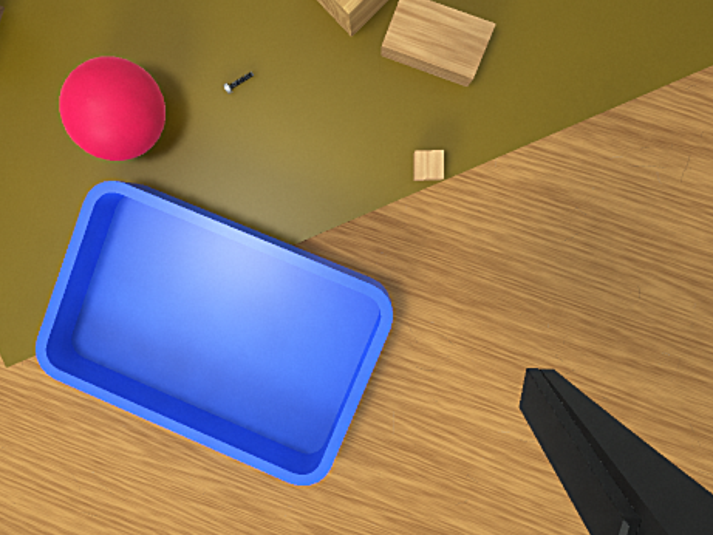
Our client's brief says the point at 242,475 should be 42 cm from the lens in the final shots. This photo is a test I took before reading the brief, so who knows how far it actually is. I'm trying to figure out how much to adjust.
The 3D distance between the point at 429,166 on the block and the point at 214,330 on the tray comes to 19 cm.
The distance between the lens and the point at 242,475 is 43 cm.
